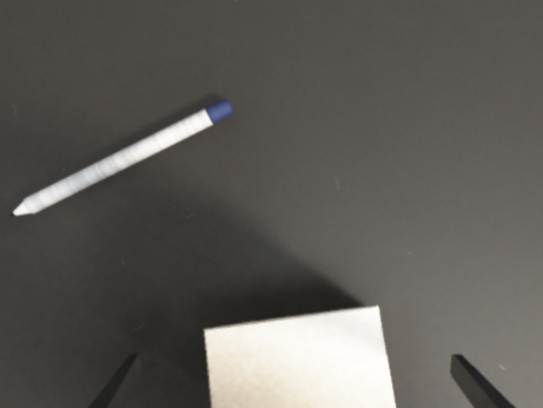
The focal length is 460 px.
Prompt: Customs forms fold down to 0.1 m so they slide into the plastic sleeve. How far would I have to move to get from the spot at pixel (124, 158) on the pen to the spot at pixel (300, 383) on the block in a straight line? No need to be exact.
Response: 0.15 m.

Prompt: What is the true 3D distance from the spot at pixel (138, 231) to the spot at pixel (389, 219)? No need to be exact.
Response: 0.13 m.

